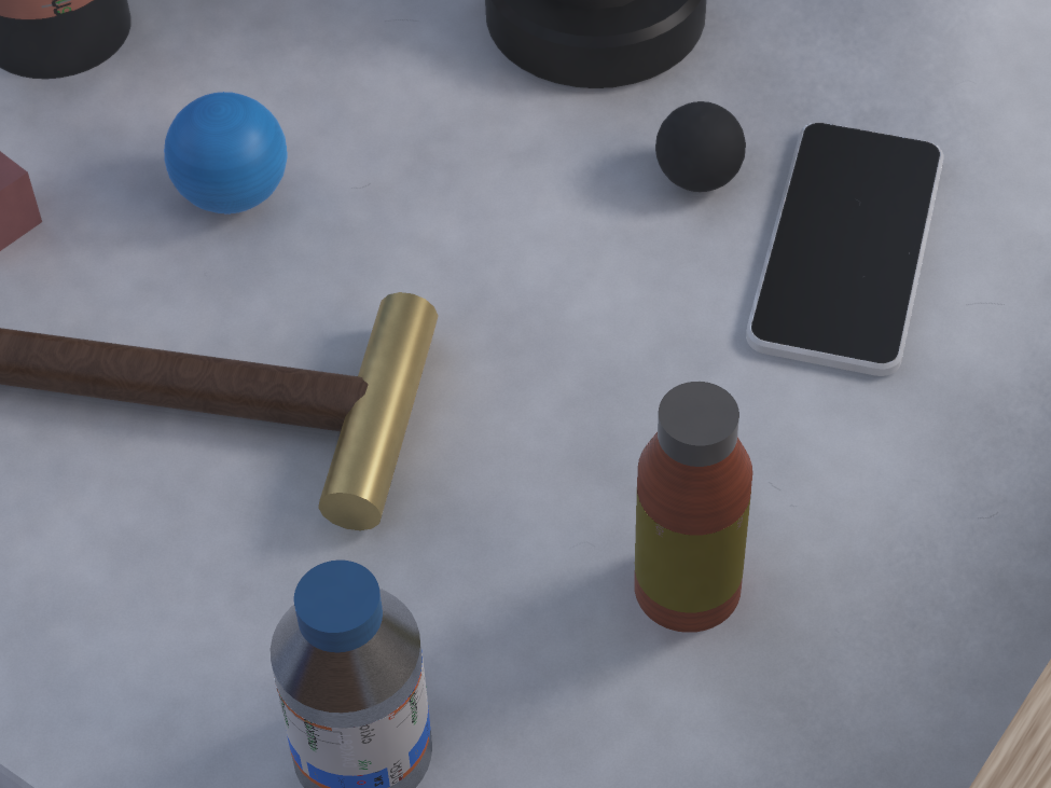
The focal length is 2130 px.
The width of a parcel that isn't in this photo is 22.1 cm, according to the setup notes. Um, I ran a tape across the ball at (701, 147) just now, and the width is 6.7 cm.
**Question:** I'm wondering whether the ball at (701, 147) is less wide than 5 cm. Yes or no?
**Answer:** No.

